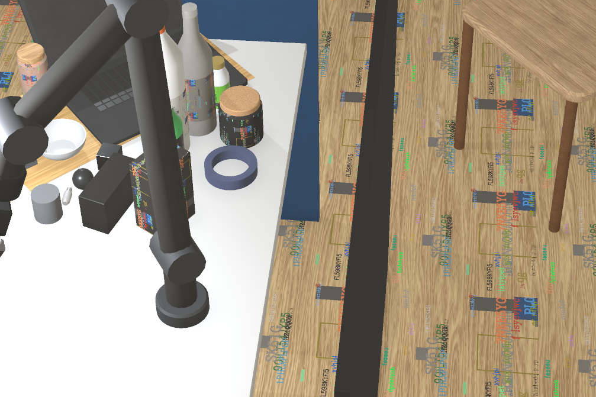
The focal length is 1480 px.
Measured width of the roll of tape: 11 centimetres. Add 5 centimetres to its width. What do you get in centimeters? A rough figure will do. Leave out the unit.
16
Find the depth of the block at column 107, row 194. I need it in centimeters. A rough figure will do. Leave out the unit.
297
